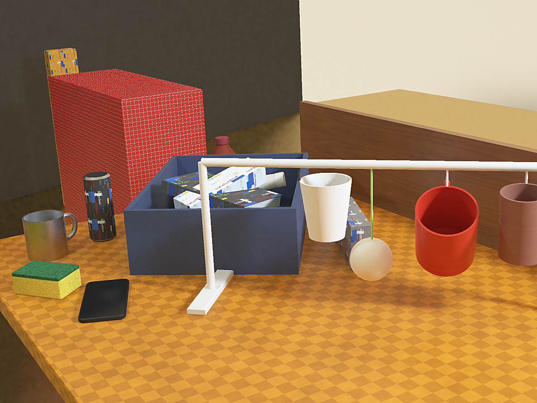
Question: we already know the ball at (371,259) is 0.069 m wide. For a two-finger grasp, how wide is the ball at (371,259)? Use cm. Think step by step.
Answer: Actual size = 6.9 cm (given)
No estimate is needed, so the answer is 6.9 cm.
